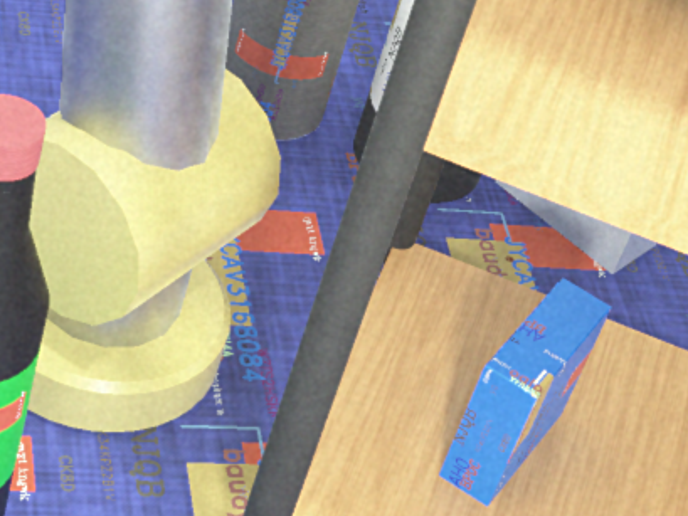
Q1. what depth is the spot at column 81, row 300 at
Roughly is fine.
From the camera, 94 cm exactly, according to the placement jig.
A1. 94 cm

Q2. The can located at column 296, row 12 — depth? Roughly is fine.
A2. 111 cm

